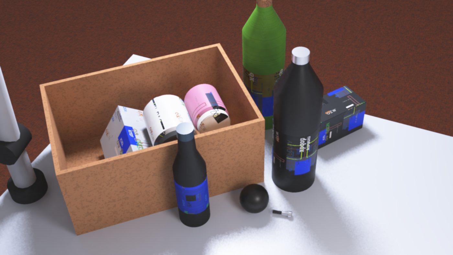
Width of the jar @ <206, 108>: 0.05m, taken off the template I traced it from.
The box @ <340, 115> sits 0.92m from the camera.
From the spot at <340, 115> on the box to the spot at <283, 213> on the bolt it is 0.19m.
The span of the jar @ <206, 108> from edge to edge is 0.05m.
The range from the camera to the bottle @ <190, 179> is 0.77m.
